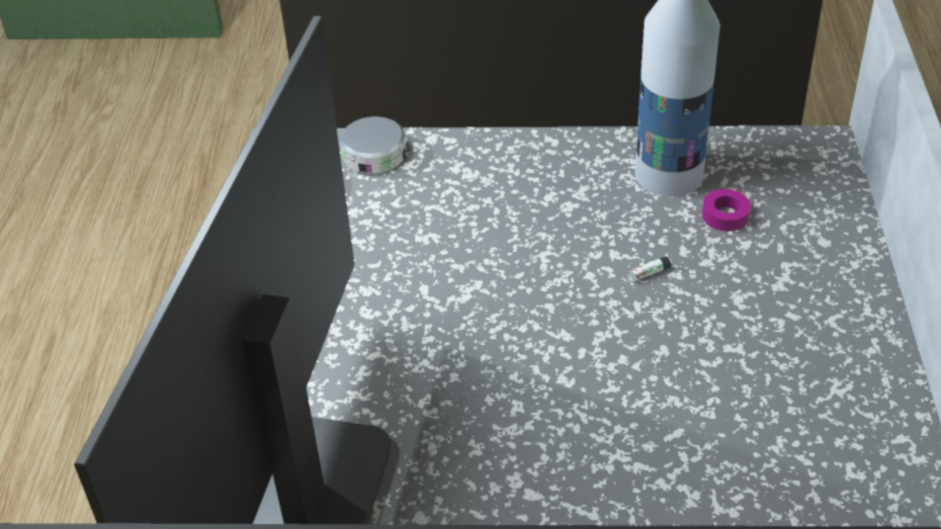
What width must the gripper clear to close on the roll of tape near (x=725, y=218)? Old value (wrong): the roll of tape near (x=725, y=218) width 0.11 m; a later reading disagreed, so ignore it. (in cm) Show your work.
Distance from the camera ≈ 159.8 cm
Edge pixels: (702, 210), (750, 210)
Span in pixels = 750 - 702 = 48 px
Focal length ≈ 1290 px
Actual span = distance from the camera · span in pixels / focal length = 159.8 · 48 / 1290 = 5.9 cm
